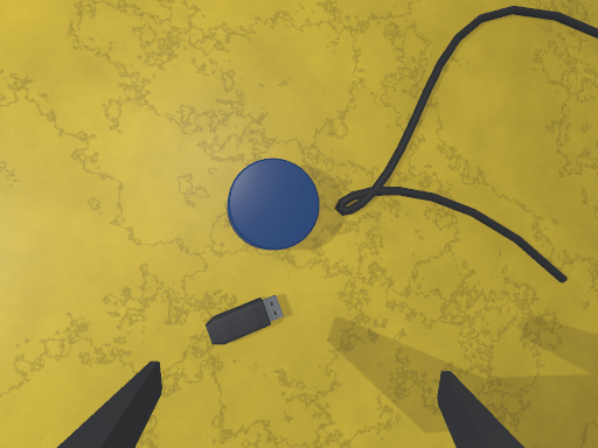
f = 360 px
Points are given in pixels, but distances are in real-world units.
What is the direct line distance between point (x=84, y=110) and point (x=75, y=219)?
I get 6.5 cm.
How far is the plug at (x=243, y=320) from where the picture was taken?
Close to 21.8 cm.
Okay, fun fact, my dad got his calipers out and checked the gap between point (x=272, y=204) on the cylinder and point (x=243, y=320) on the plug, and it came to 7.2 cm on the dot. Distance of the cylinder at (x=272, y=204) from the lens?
The depth is 21.4 cm.
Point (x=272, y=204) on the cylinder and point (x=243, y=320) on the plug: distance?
Straight line: 7.2 cm.
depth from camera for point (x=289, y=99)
The camera is 24.5 cm from point (x=289, y=99).
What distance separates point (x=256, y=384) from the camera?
22.8 cm.
